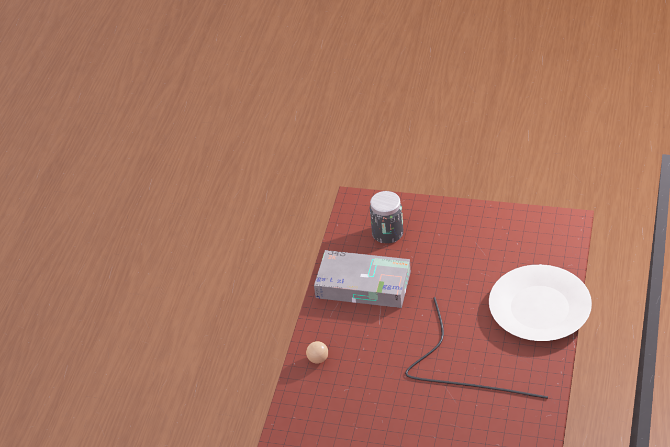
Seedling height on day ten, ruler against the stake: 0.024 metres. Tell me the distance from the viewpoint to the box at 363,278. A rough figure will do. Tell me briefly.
2.8 metres, roughly.

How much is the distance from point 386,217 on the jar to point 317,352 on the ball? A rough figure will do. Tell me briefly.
Approximately 0.3 metres.

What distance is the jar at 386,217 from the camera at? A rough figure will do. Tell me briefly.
Estimated at 2.9 metres.

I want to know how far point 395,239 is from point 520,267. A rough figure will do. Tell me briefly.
Looks like 0.3 metres.

